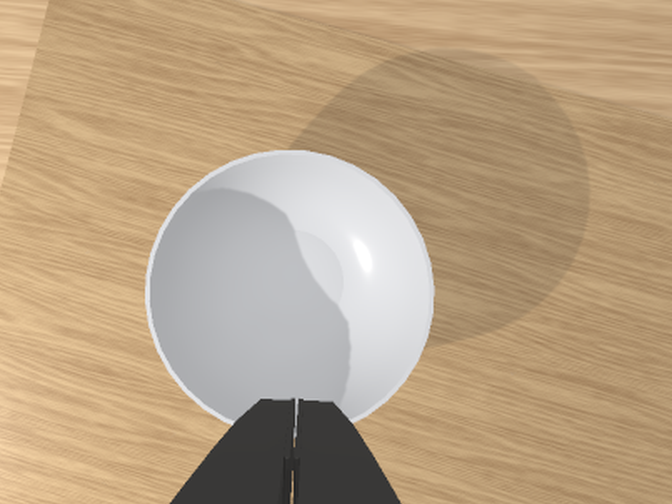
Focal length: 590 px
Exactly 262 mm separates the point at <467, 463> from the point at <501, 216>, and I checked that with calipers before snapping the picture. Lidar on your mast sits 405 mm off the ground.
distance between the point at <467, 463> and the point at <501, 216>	262 mm
